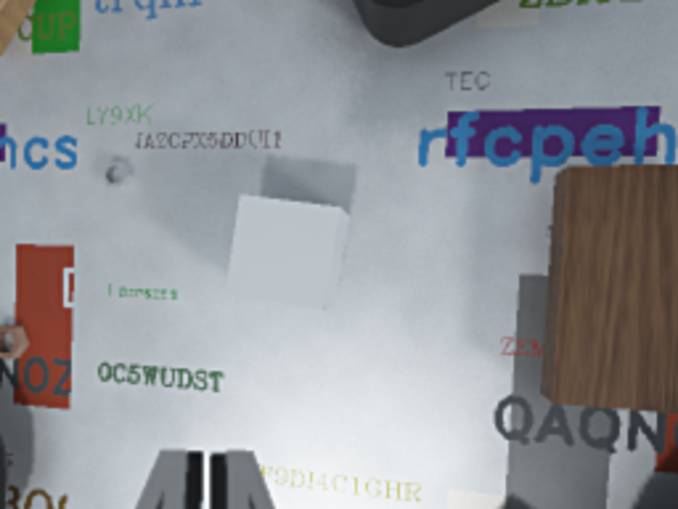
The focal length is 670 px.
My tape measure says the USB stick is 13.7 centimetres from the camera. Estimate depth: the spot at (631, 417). 23 centimetres.
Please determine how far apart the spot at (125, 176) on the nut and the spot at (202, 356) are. 7.3 centimetres.
